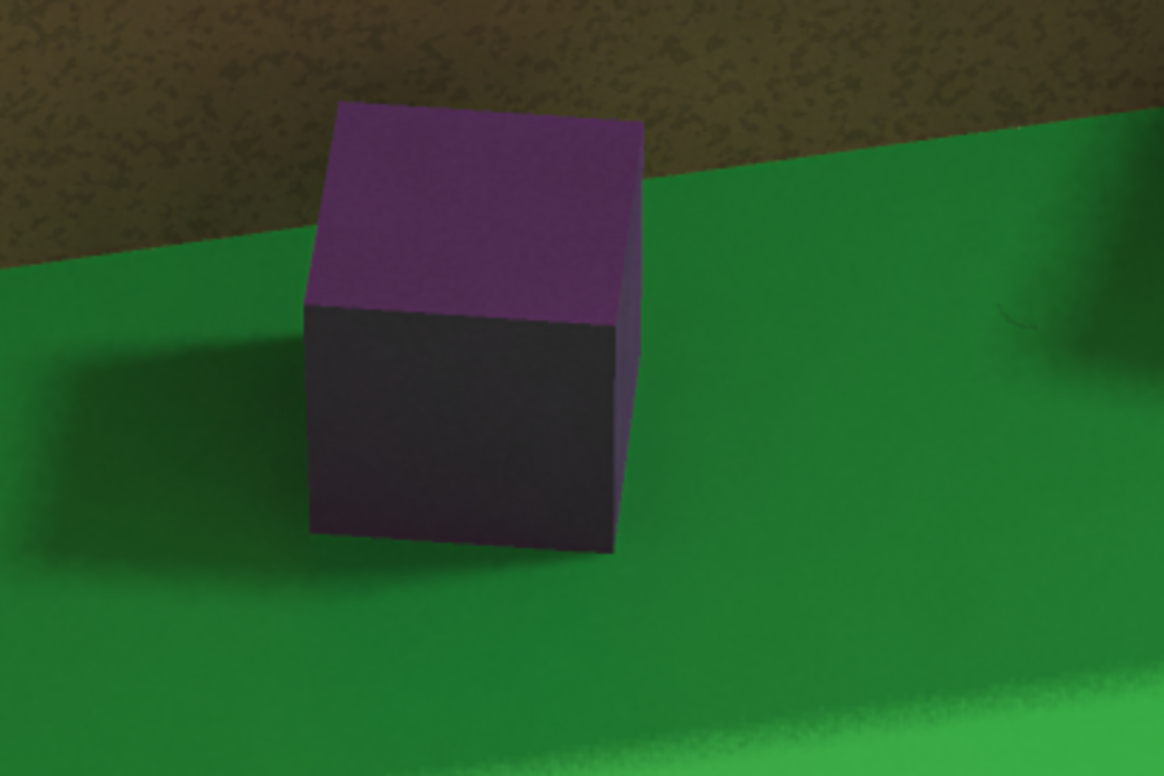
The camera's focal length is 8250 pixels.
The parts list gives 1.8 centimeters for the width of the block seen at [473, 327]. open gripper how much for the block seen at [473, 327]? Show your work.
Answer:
Real size = 1.8 cm (from the question)
So the width is 1.8 cm.
